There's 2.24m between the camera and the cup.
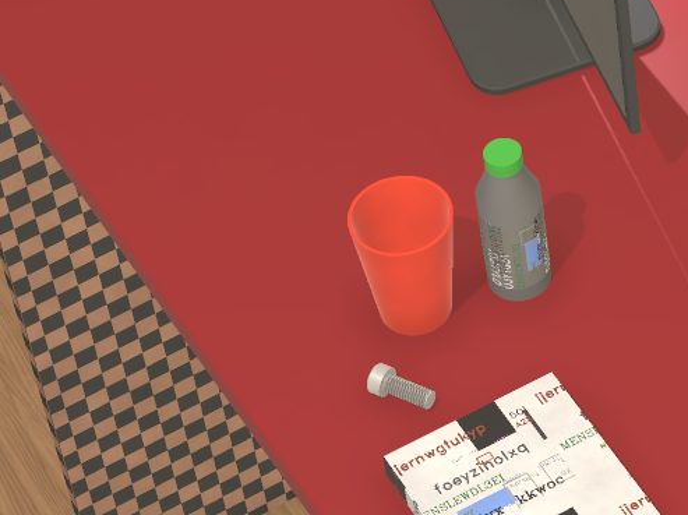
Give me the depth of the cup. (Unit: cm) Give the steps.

Depth = 224.0 cm (your figure)
So the depth is 224.0 cm.
